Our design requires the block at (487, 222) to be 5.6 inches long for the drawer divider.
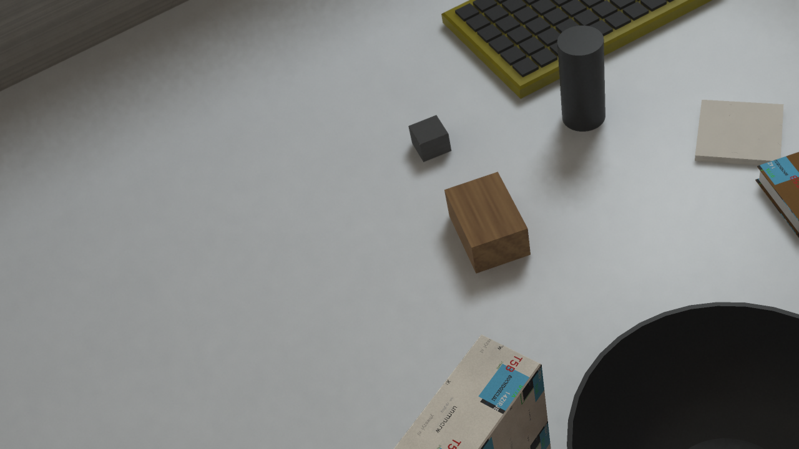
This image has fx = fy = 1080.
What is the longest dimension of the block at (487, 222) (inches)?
Maybe 2.7 inches.
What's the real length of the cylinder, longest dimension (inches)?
close to 3.4 inches
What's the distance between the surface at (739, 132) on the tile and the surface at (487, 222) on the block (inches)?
Just about 8.6 inches.
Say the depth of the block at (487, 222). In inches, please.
Depth: 31.1 inches.
